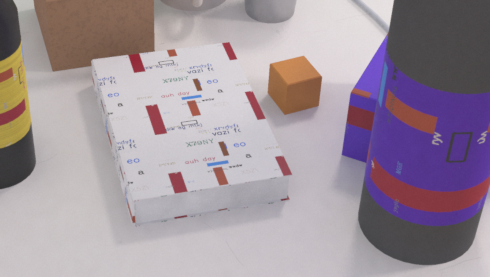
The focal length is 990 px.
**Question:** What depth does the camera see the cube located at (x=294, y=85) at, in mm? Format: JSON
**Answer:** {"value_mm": 812}

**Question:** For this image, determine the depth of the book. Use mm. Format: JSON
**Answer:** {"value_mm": 764}

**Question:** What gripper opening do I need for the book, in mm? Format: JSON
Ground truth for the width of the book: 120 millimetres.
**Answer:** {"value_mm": 120}

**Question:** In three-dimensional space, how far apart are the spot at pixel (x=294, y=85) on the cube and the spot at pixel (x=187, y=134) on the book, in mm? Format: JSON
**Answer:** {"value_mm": 102}

